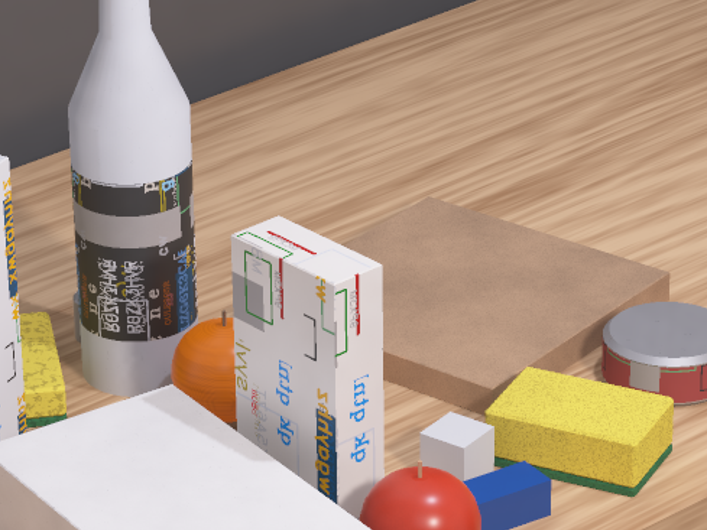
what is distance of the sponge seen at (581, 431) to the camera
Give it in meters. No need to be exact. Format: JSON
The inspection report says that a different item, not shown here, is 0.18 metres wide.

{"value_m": 2.1}

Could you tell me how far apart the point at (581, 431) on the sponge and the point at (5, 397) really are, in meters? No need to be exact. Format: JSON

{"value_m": 0.4}

